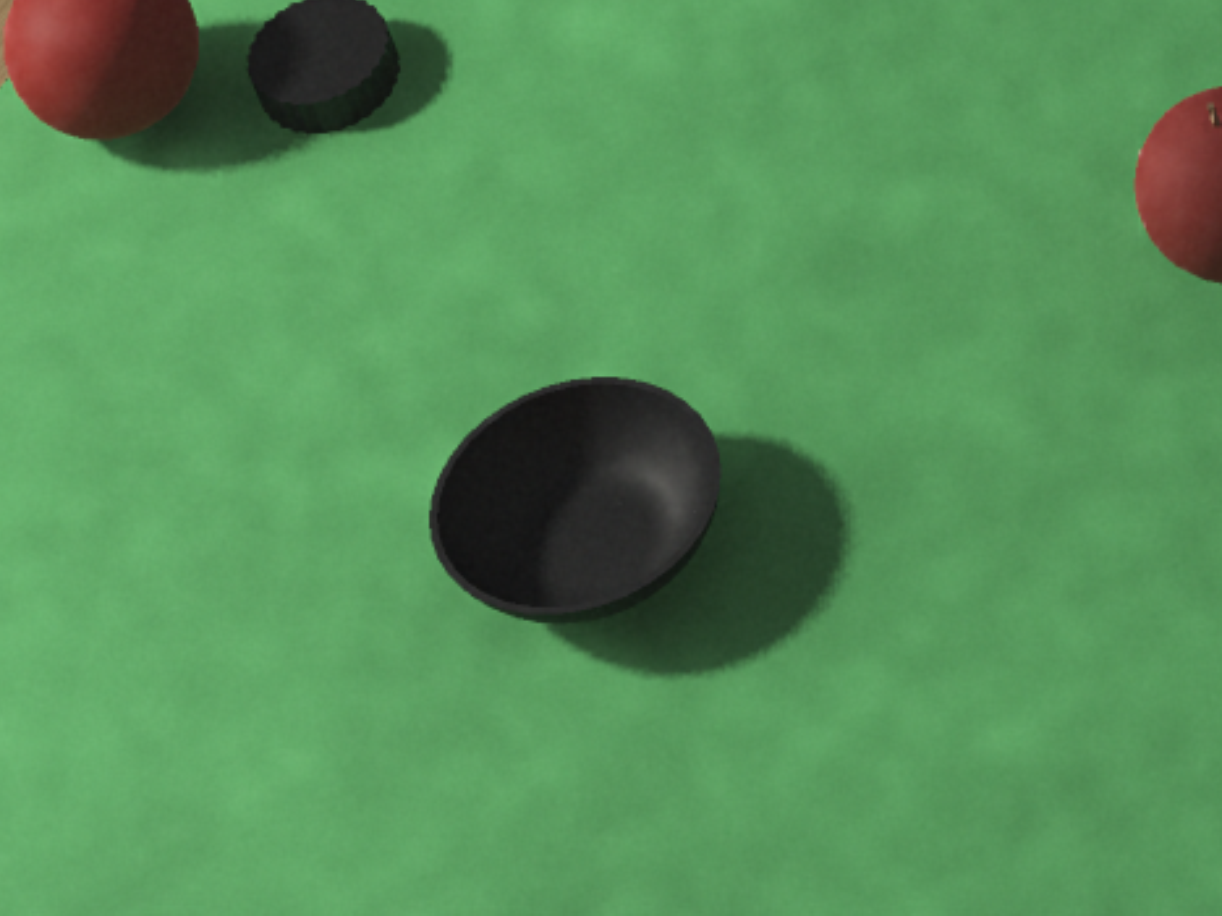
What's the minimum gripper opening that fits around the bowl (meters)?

0.1 metres.

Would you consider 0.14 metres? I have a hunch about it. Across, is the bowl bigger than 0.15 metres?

Nope.

